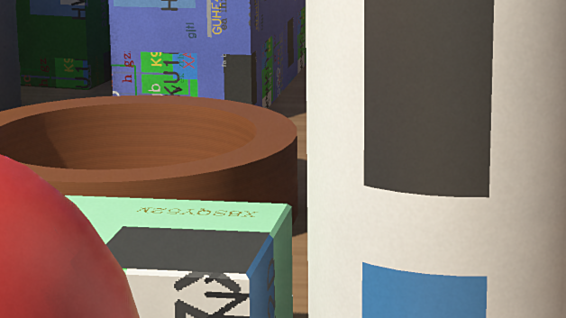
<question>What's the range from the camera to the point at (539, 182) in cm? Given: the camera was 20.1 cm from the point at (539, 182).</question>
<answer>20.1</answer>
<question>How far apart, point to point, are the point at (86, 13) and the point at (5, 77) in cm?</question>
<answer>5.4</answer>
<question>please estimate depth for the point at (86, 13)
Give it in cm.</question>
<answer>54.5</answer>
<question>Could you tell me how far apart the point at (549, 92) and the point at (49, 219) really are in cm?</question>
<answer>7.5</answer>
